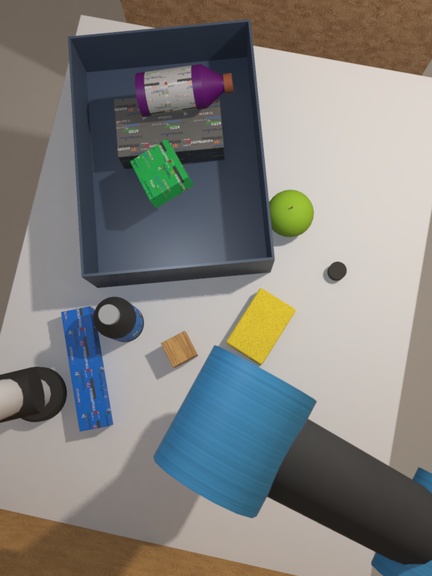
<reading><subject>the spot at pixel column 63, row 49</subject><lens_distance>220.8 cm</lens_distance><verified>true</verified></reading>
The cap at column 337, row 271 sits 109.6 cm from the camera.
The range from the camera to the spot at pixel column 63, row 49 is 220.8 cm.
